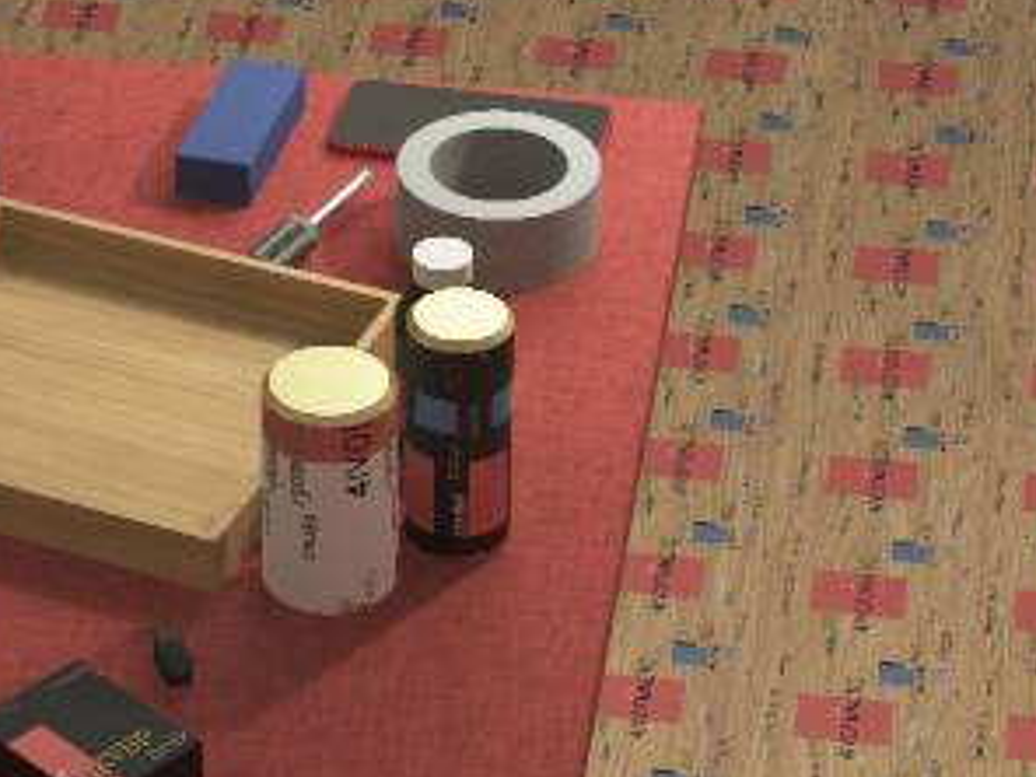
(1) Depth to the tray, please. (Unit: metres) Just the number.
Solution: 2.46
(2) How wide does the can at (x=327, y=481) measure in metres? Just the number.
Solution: 0.06
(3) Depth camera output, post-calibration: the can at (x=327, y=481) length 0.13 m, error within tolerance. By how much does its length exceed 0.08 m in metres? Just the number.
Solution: 0.05
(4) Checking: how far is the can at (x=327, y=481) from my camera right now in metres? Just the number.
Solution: 2.2
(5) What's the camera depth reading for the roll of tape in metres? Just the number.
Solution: 2.54
